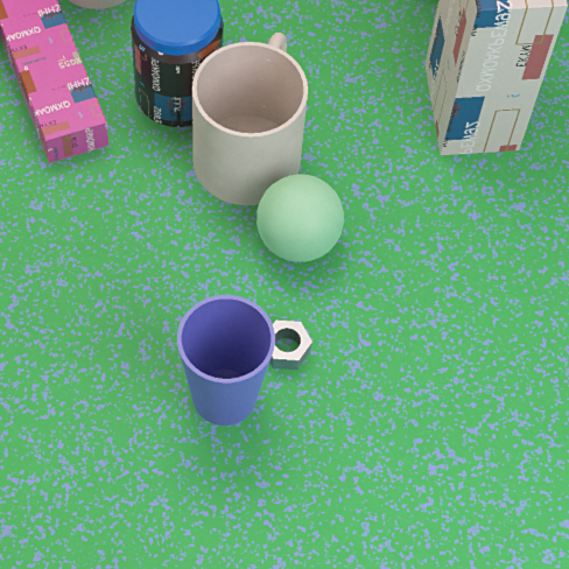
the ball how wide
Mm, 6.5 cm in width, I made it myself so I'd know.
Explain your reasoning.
Actual size = 6.5 cm (your figure)
So the width is 6.5 cm.
